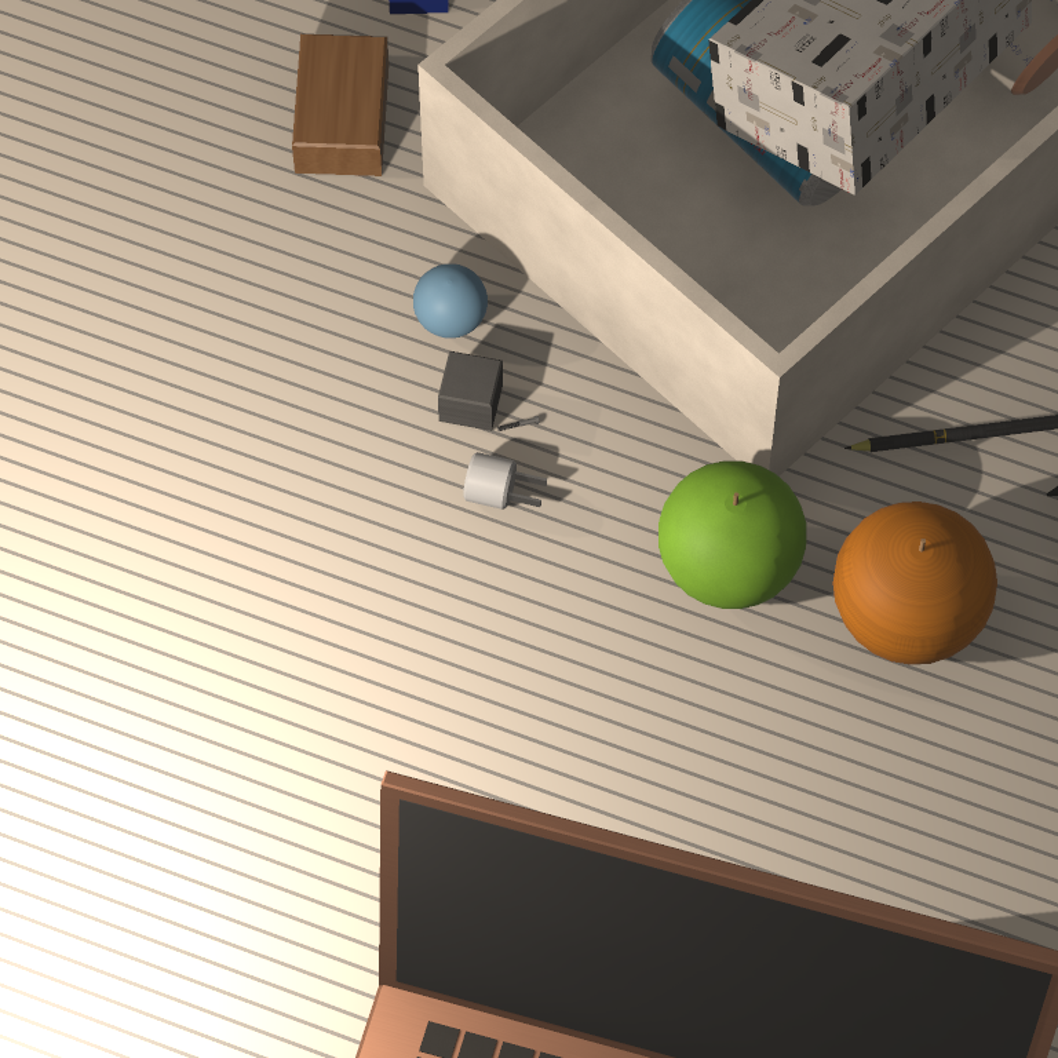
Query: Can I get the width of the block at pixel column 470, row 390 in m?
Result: About 0.03 m.
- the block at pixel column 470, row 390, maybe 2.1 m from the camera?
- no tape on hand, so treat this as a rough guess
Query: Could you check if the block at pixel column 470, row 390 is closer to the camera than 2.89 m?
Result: yes
